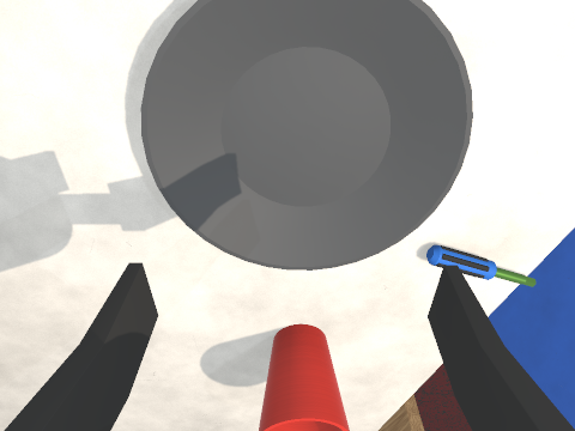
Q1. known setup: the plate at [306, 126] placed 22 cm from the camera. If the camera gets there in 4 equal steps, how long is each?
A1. 5.5 cm

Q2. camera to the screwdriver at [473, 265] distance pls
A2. approximately 27.1 cm

